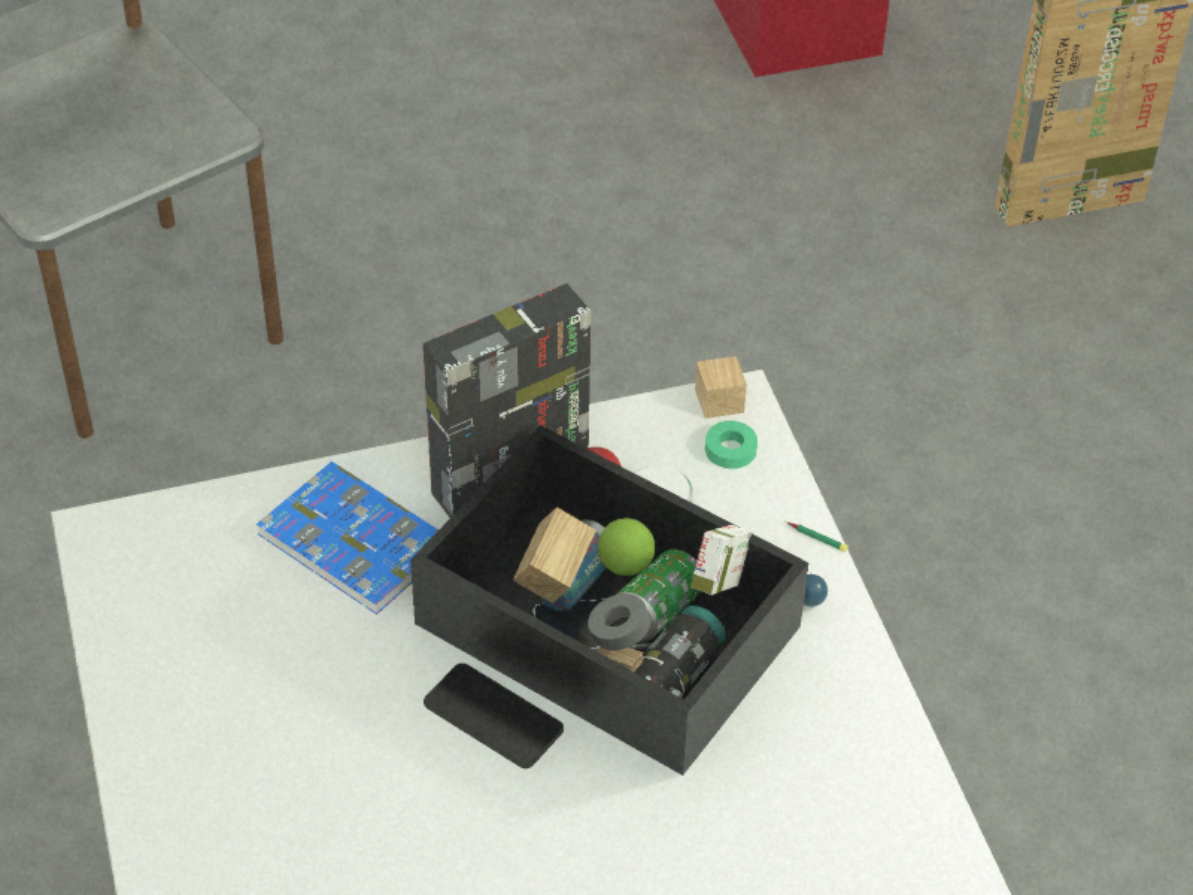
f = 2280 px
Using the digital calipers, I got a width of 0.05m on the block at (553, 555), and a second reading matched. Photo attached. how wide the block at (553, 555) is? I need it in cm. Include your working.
Real size ≈ 5.0 cm (from the question)
No estimate is needed, so the answer is 5.0 cm.
